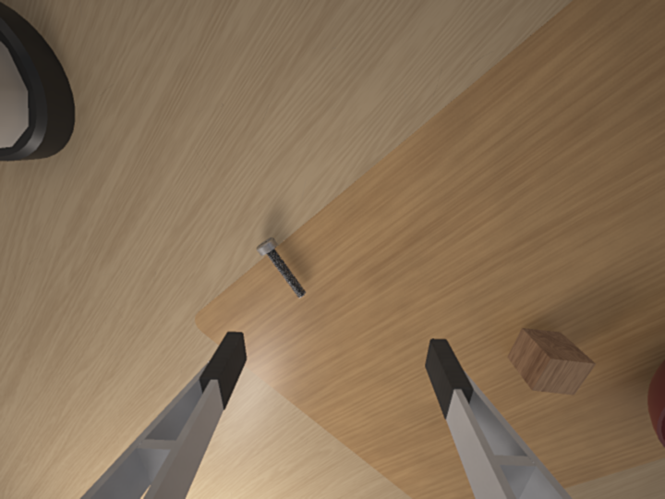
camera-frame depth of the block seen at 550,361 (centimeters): 19
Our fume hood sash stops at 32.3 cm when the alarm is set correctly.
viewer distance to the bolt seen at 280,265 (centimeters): 19.4
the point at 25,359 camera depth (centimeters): 26.1
